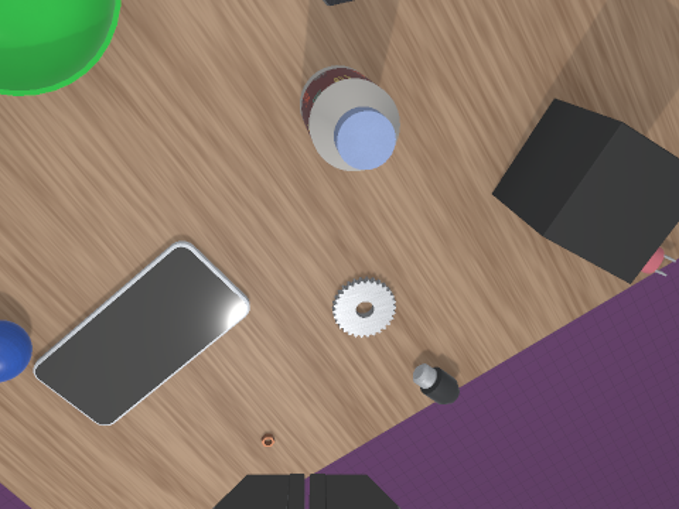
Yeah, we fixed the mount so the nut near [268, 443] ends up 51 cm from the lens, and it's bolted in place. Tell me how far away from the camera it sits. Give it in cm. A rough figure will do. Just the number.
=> 51
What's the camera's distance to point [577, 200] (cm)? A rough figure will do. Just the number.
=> 37
